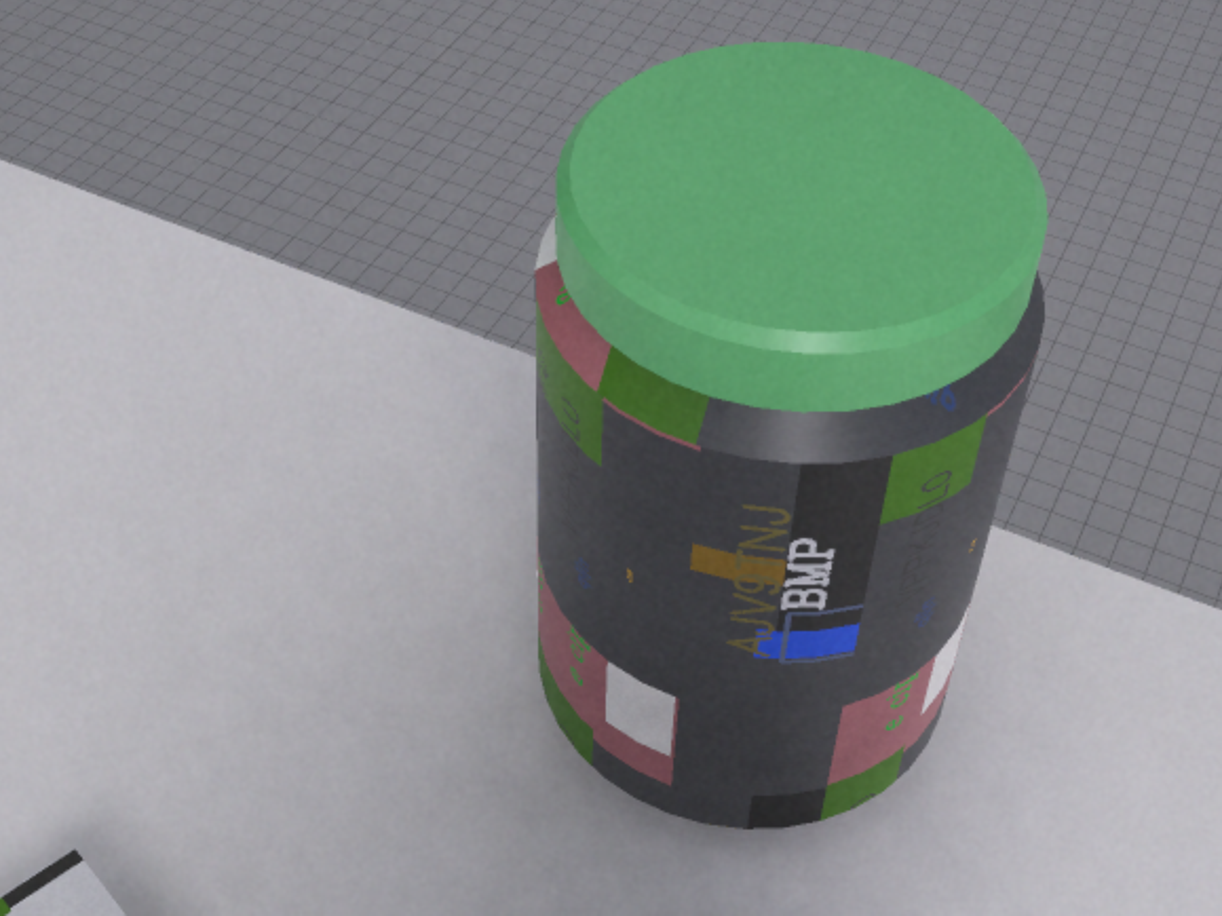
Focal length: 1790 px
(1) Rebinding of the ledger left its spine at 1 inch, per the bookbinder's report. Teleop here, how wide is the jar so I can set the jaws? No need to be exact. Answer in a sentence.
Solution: Edge to edge, the jar spans 3 inches.
